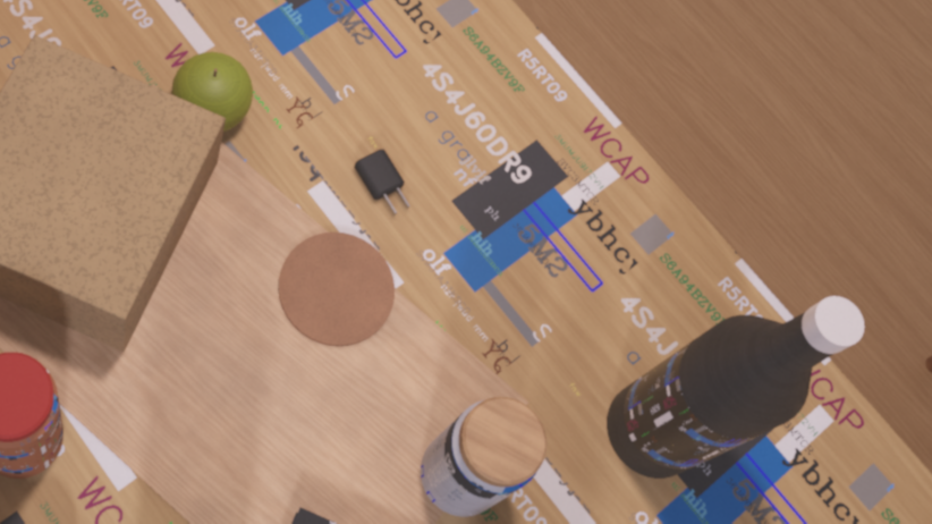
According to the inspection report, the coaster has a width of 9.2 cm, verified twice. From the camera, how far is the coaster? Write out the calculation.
Actual span ≈ 9.2 cm, as given
Opposite edges: (295, 247), (377, 330)
Span in pixels = √((377 - 295)² + (330 - 247)²) = 117 px
Focal length ≈ 1340 px
Depth = focal length · actual span / span in pixels = 1340 · 9.2 / 117 = 105.4 cm
